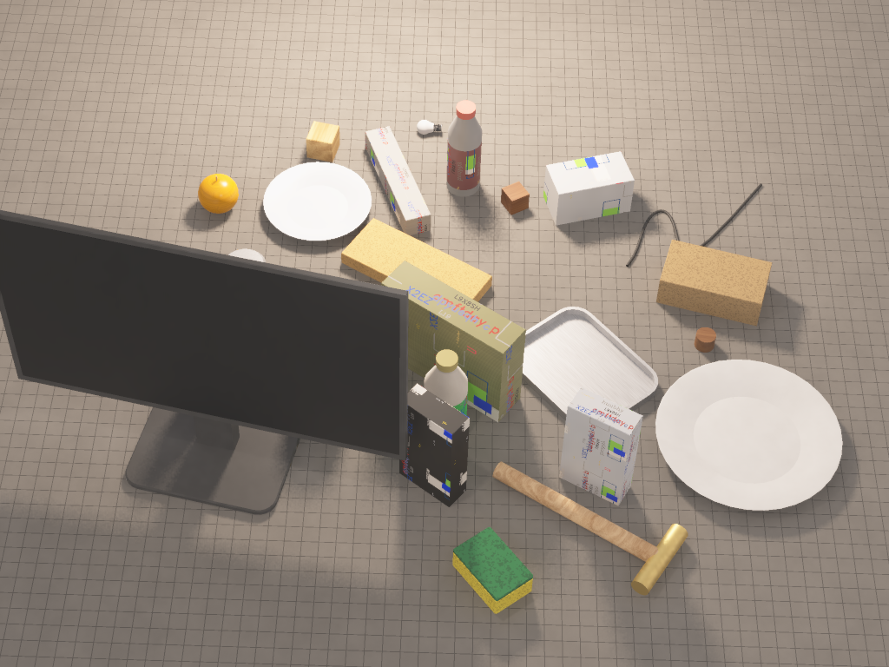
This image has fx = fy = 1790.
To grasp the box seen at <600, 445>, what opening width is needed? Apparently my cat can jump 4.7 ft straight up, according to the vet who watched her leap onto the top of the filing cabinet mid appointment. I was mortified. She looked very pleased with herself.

about 0.3 ft

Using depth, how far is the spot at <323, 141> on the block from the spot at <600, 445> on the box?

about 2.5 ft

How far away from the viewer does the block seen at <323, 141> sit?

about 9.4 ft

